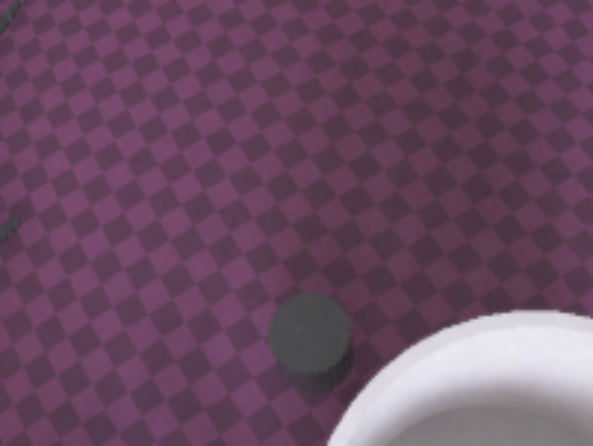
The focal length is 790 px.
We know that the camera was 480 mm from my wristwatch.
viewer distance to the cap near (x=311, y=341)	206 mm.
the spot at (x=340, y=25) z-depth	278 mm.
